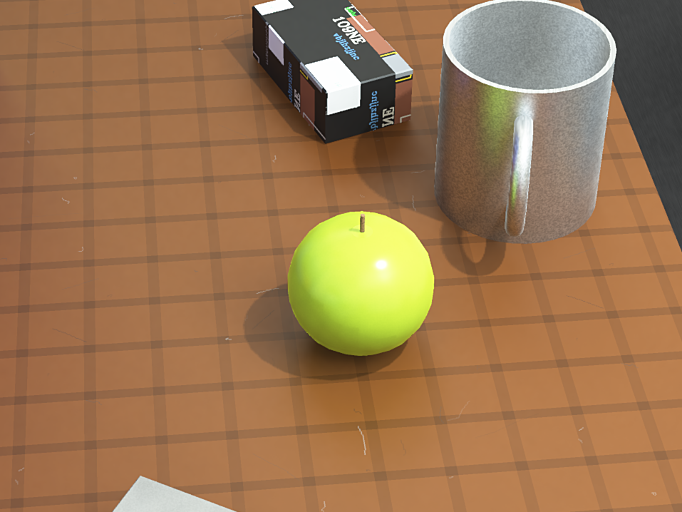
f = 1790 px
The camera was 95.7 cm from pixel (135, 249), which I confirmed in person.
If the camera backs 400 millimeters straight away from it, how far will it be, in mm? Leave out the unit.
1357
